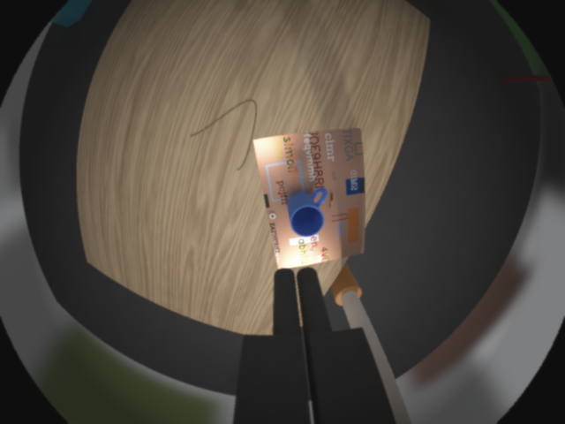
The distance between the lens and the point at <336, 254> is 49 cm.
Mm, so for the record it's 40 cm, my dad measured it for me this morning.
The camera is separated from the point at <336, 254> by 40 cm.
